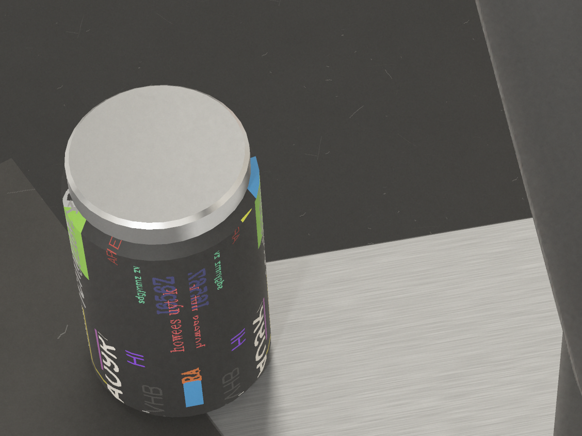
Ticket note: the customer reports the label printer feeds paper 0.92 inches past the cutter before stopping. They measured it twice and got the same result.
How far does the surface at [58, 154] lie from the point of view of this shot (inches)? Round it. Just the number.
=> 97
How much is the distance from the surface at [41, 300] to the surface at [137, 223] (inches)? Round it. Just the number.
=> 7
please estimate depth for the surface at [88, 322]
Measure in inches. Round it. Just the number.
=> 44
